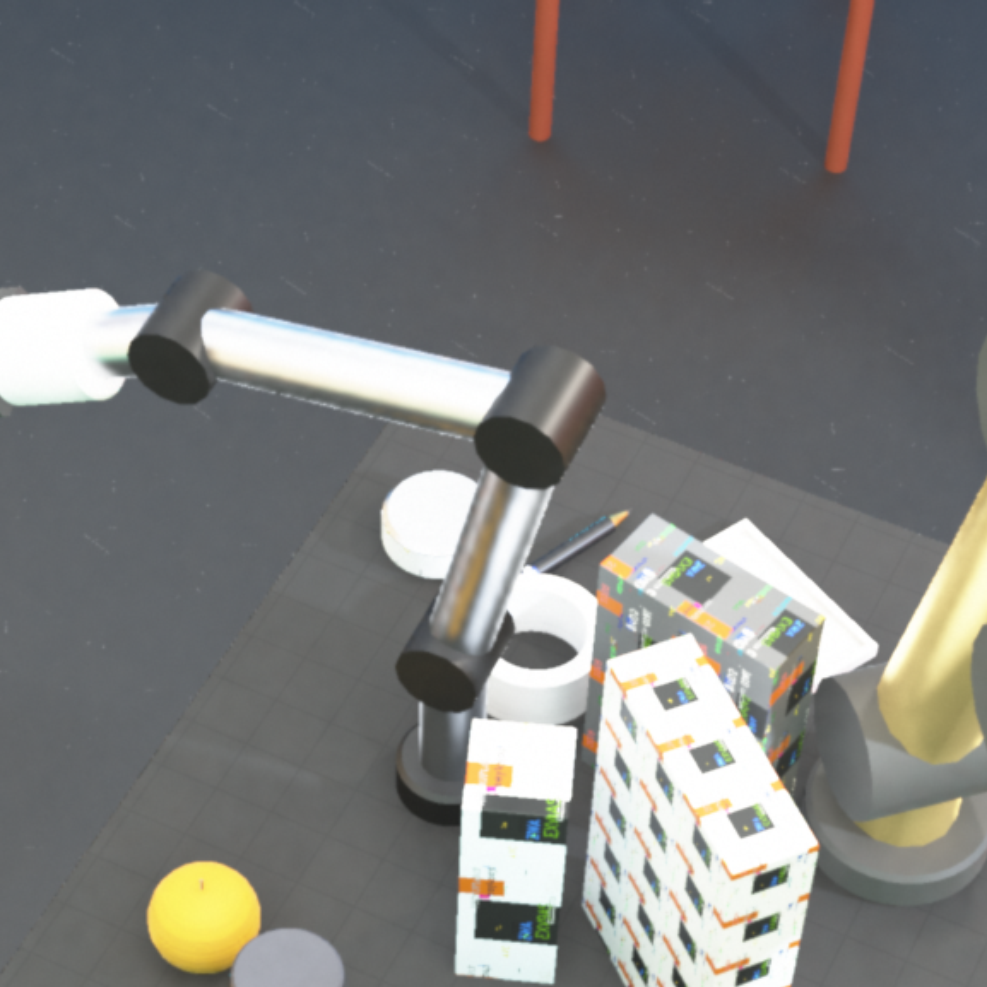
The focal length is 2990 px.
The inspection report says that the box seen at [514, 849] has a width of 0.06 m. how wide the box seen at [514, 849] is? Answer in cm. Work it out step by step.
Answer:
True span ~ 6.0 cm (your figure)
No estimate is needed, so the answer is 6.0 cm.
